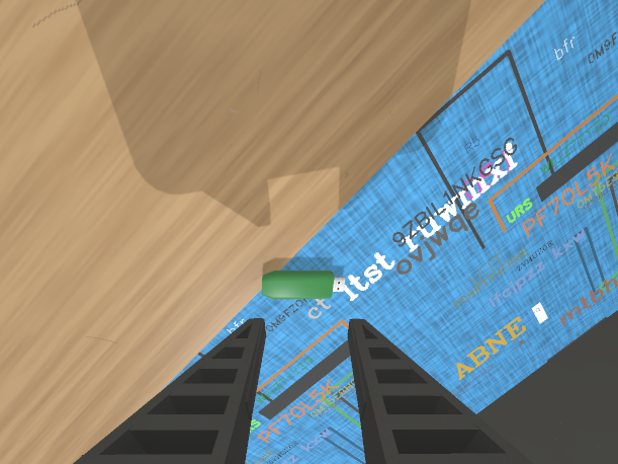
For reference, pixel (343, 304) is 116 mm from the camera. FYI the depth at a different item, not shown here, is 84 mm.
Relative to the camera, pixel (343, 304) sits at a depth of 116 mm.
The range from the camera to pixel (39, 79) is 73 mm.
